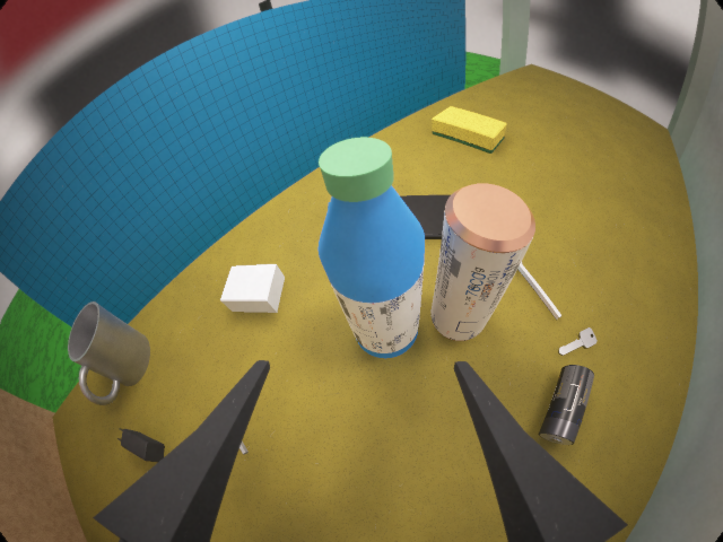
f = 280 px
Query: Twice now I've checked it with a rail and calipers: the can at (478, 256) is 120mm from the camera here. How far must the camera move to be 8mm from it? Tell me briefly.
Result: That comes to 112mm.
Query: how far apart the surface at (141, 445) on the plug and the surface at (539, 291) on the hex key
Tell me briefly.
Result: 385mm
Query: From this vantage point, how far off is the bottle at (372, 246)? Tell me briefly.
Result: 110mm from the camera.
